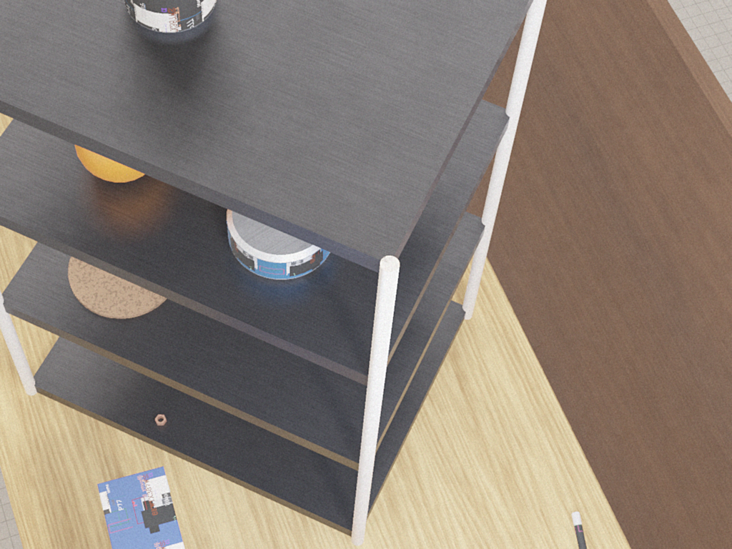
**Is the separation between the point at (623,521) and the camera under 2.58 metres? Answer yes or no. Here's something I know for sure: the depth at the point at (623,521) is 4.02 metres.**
No

